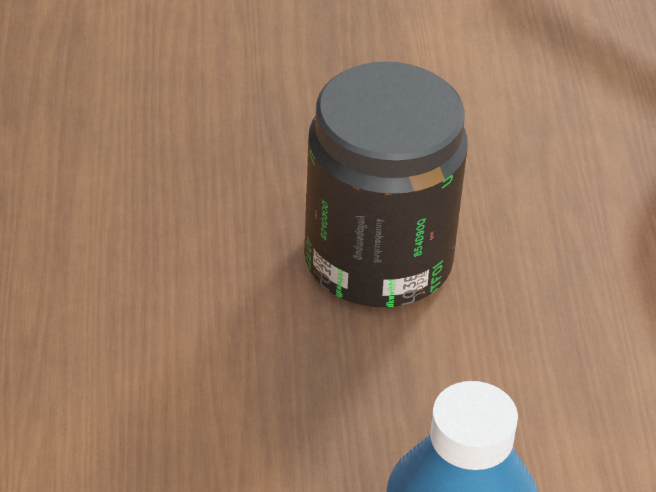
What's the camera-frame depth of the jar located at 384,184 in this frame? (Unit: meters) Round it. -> About 0.82 m.
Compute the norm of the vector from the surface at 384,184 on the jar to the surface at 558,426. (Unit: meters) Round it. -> ~0.14 m
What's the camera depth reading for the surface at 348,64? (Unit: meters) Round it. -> That's 1.02 m.
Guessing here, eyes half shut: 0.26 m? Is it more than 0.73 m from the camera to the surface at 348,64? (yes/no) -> Yes.
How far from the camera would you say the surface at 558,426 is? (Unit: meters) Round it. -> 0.83 m from the camera.
